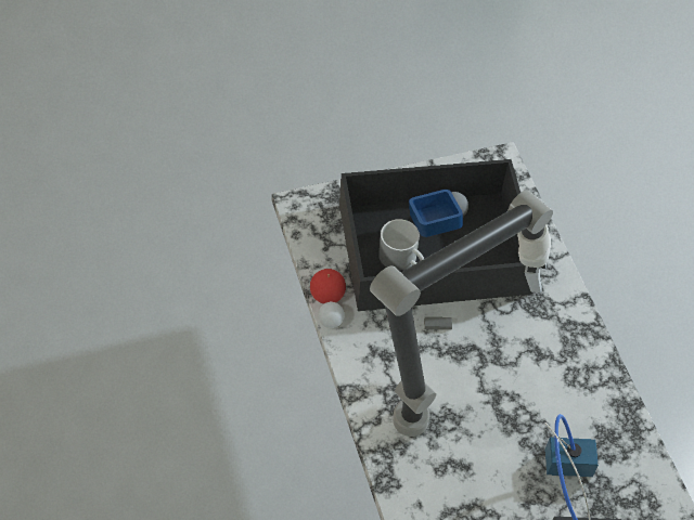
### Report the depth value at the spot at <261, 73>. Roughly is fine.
407 cm or so.

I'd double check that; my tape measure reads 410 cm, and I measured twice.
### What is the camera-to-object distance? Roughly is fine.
410 cm from the camera.

